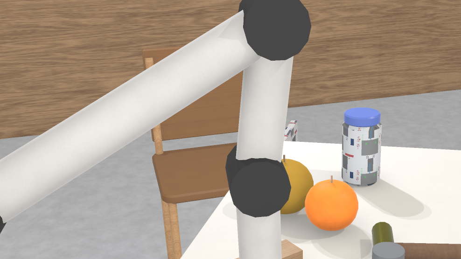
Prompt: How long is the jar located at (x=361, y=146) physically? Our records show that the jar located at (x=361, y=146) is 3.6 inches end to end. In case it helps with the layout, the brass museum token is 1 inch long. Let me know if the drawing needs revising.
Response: 3.6 inches.

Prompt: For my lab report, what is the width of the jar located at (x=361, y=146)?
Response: 1.7 inches.

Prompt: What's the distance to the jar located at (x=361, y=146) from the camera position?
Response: 26.8 inches.

